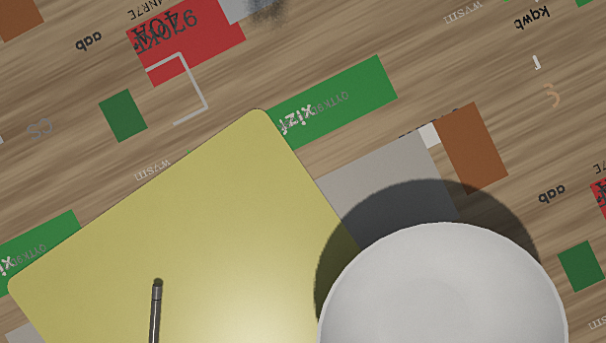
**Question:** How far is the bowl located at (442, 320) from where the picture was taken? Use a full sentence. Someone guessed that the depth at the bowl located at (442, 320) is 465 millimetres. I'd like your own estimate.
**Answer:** Relative to the camera, the bowl located at (442, 320) sits at a depth of 411 millimetres.

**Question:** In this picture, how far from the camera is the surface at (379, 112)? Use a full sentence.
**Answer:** Measured from the camera, the surface at (379, 112) is 397 millimetres away.

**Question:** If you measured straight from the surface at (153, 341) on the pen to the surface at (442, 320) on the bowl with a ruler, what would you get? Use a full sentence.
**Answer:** The segment joining the surface at (153, 341) on the pen and the surface at (442, 320) on the bowl has a length of 245 millimetres.

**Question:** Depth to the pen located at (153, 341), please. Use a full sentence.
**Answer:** Seen from the camera, the pen located at (153, 341) lies at a depth of 390 millimetres.

